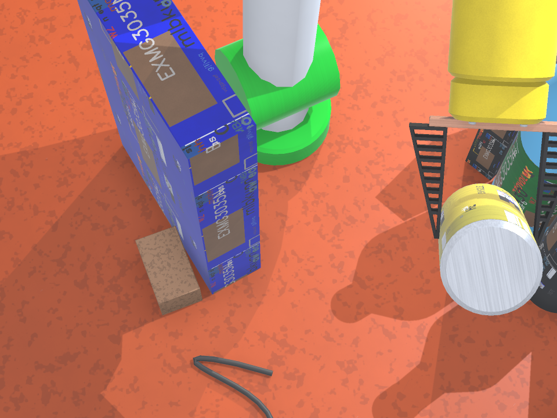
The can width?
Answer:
Around 6.4 centimetres
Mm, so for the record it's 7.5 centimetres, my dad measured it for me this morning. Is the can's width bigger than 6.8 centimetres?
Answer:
Yep
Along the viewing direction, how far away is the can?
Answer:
Around 66.6 centimetres
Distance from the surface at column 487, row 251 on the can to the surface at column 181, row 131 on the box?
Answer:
Around 29.6 centimetres
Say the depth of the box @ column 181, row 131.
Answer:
Around 79.7 centimetres
